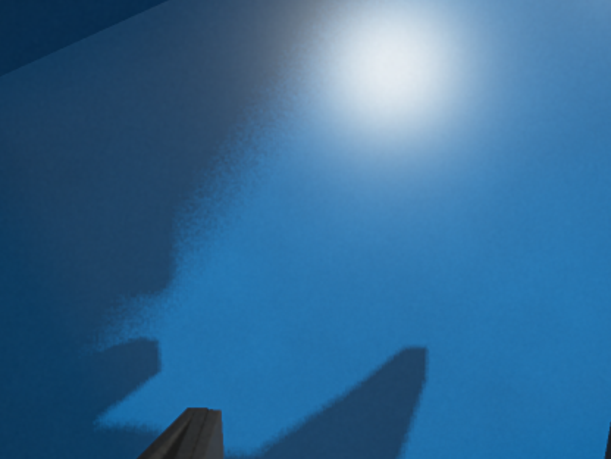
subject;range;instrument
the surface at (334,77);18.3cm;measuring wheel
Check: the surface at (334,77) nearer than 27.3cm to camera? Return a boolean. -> true
